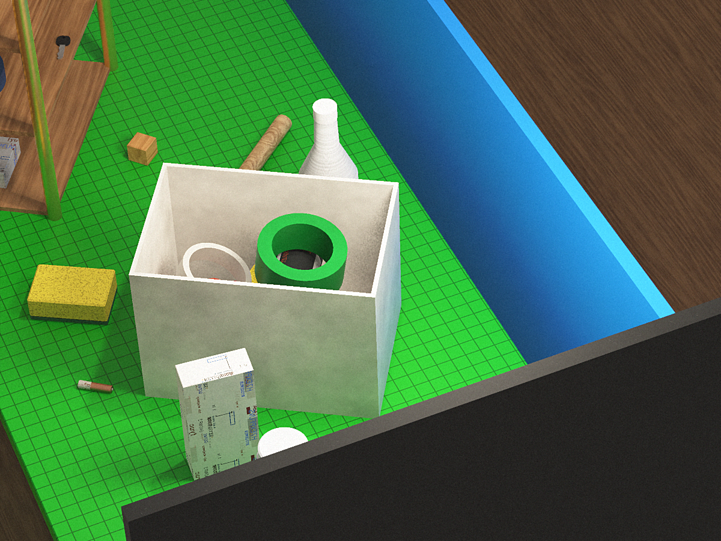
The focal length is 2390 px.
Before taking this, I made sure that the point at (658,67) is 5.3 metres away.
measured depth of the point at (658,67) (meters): 5.3
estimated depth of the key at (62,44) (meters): 3.74
